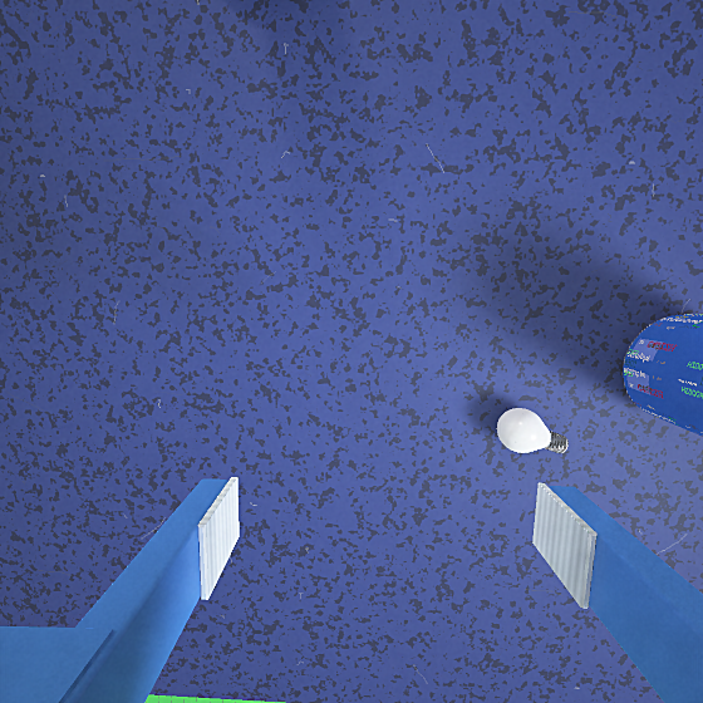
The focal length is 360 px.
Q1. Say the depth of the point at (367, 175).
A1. Around 22 cm.

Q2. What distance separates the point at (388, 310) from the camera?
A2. Around 23.2 cm.

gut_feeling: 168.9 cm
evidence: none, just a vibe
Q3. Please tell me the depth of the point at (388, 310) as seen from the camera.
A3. Around 23.2 cm.

